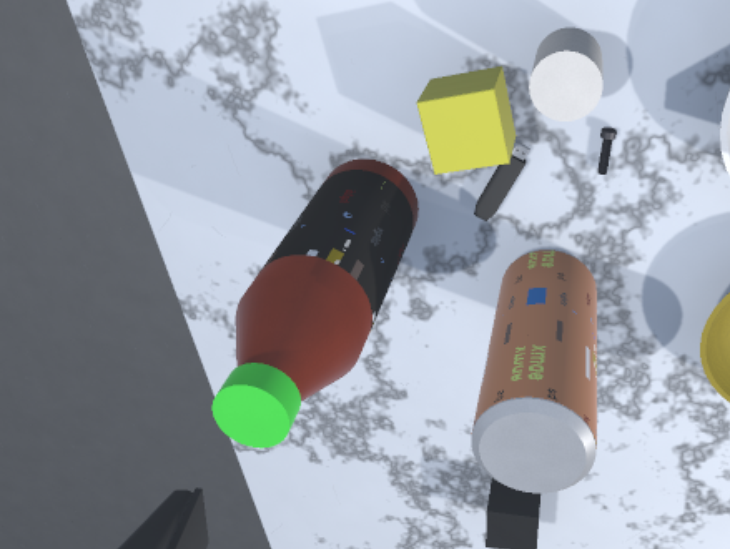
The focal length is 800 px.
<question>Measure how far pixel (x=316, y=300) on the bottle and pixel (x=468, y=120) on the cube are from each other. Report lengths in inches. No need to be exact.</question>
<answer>4</answer>
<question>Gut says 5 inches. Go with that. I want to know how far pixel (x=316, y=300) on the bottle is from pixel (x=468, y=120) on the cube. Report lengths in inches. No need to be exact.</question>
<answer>4</answer>
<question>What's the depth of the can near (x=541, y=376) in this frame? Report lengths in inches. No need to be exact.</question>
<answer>13</answer>
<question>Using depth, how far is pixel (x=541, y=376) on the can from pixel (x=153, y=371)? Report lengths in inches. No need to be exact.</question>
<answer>66</answer>
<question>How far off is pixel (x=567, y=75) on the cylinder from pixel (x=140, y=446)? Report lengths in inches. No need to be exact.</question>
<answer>75</answer>
